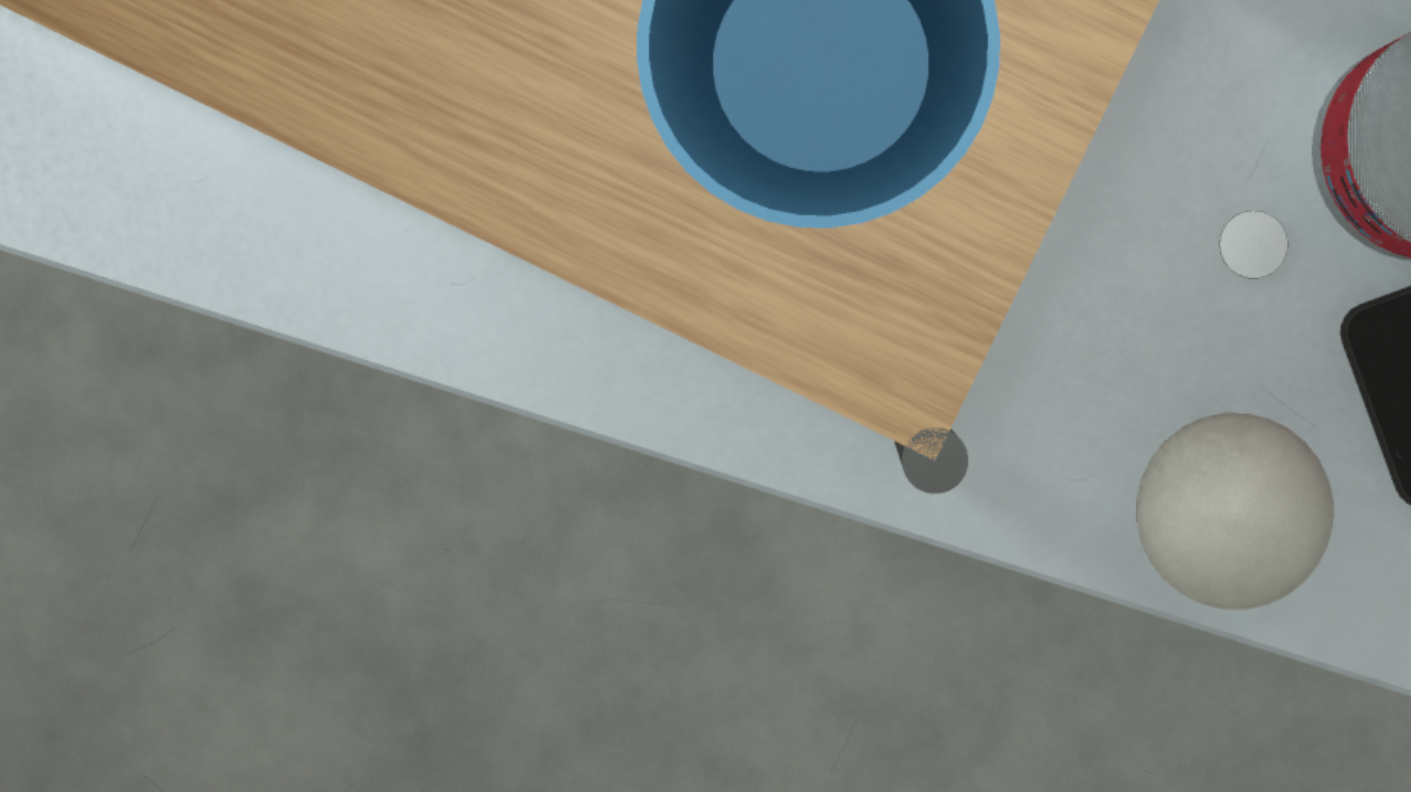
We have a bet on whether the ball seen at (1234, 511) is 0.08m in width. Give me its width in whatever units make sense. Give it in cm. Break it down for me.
Distance from the camera: about 199.6 cm
Opposite edges: (1136, 511), (1332, 511)
Apparent size = 1332 - 1136 = 196 px
Focal length: about 5960 px
Actual size = distance from the camera * apparent size / focal length = 199.6 * 196 / 5960 = 6.6 cm
